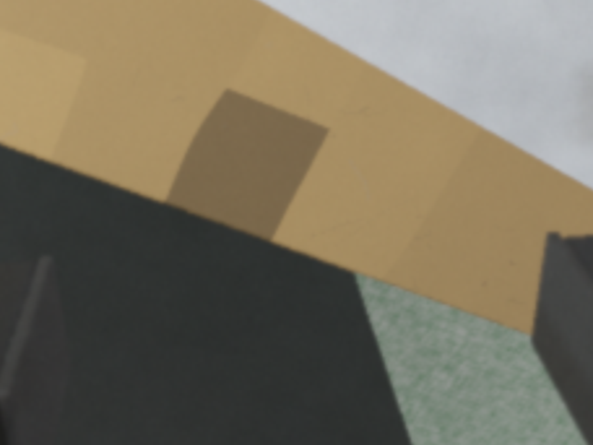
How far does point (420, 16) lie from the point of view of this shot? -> 253 mm
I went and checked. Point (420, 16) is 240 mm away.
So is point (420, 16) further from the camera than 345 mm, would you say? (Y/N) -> N
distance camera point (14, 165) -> 792 mm
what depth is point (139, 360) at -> 647 mm
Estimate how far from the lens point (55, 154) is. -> 248 mm
